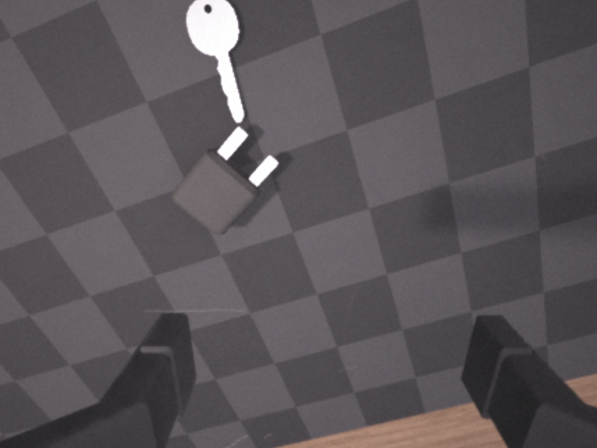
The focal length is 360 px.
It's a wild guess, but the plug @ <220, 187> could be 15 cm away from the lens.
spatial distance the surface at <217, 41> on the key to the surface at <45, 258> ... 17.7 cm.
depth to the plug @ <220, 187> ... 19.9 cm.
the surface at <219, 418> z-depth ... 29.3 cm.
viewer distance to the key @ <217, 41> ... 18.4 cm.
